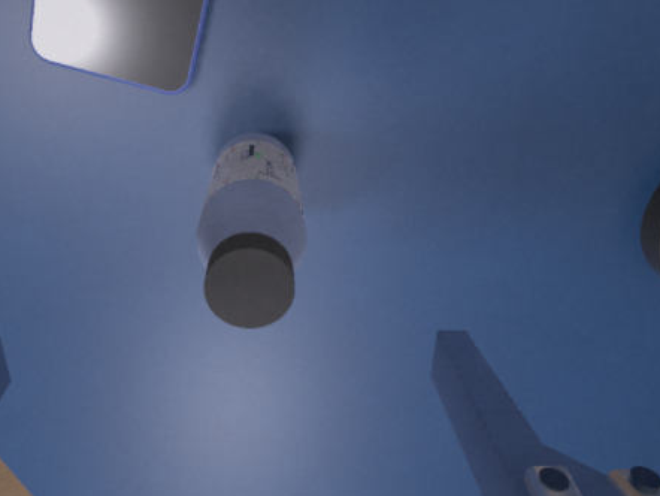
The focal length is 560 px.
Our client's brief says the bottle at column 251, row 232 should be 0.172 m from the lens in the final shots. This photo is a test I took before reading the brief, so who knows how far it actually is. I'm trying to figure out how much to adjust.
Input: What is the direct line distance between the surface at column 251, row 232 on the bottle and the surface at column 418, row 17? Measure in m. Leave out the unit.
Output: 0.149
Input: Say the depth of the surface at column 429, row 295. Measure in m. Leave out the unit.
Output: 0.338
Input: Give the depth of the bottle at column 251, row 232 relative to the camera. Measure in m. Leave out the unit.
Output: 0.188
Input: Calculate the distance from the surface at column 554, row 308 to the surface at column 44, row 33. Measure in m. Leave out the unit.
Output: 0.313
